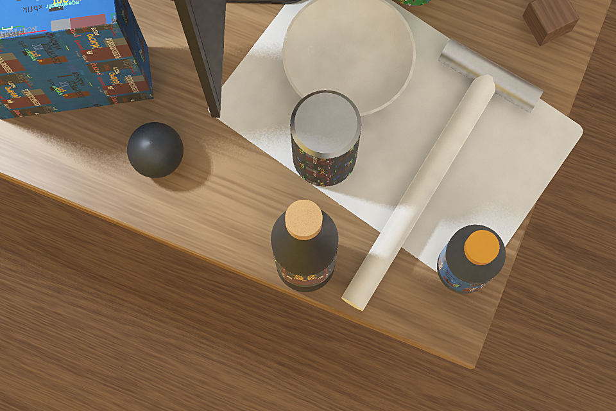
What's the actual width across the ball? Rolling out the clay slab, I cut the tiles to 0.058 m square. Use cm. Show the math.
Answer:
Depth ≈ 104.5 cm
Edge pixels: (127, 149), (183, 149)
Span in pixels = 183 − 127 = 56 px
Focal length ≈ 1050 px
Real span = depth × span in pixels ÷ focal length = 104.5 × 56 ÷ 1050 = 5.6 cm
